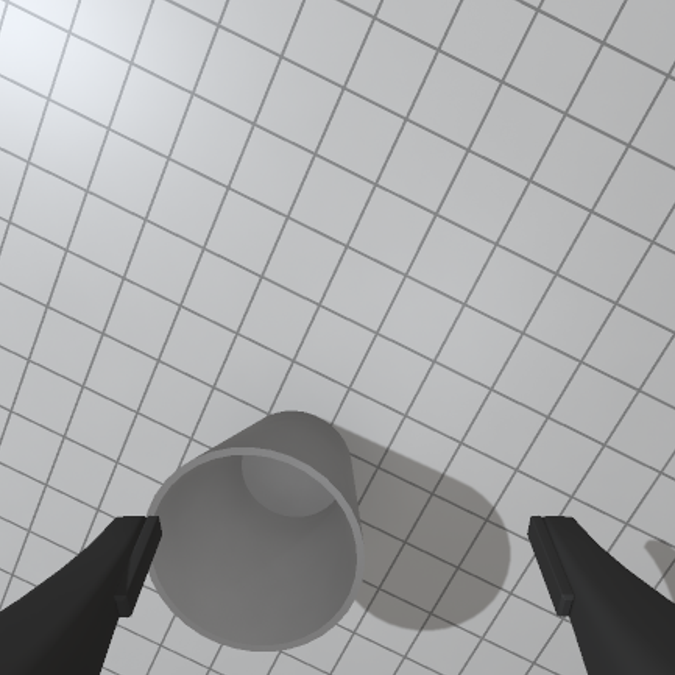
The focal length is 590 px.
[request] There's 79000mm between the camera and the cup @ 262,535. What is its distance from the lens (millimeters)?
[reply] That 79000mm doesn't fit this picture. I'd estimate 297mm.
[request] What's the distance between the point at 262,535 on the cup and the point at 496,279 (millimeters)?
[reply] 173mm
